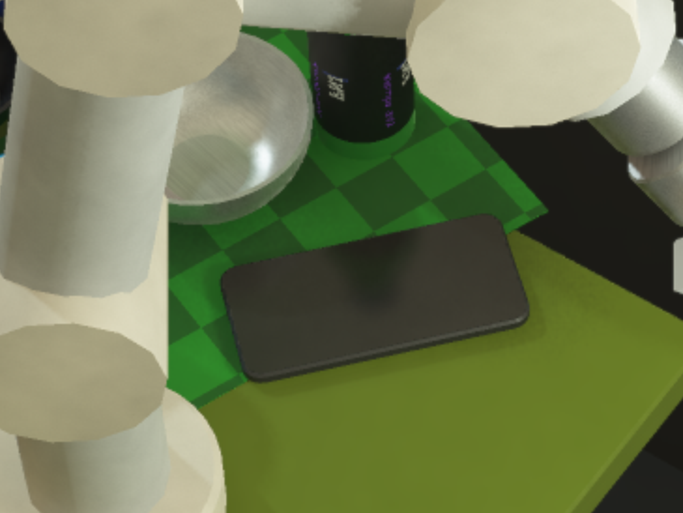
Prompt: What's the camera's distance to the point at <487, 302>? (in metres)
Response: 1.83

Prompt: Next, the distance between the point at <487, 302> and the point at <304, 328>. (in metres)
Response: 0.1

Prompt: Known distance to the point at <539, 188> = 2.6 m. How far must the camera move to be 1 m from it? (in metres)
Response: 1.6

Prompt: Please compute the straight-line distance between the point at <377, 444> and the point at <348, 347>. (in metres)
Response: 0.06

